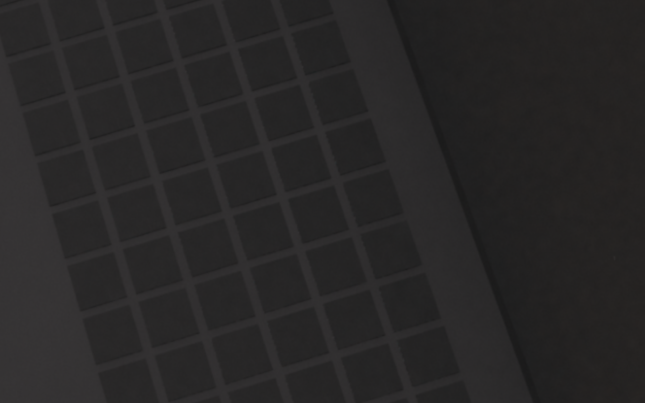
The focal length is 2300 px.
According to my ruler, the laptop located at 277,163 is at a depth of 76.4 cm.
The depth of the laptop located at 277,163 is 76.4 cm.
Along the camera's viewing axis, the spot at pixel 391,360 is 74 cm out.
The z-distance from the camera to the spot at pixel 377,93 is 77.3 cm.
